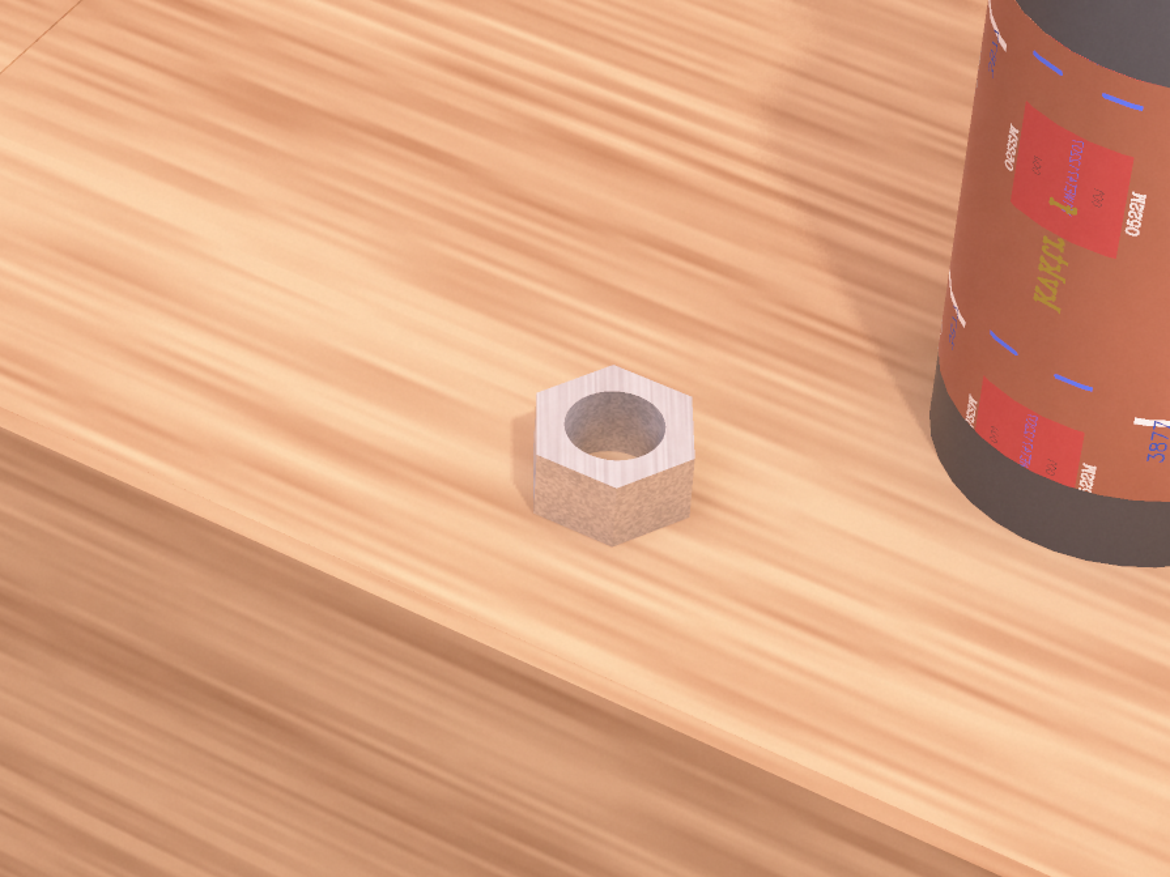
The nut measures 26 mm across.
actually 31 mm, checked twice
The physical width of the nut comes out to 31 mm.
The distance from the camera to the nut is 823 mm.
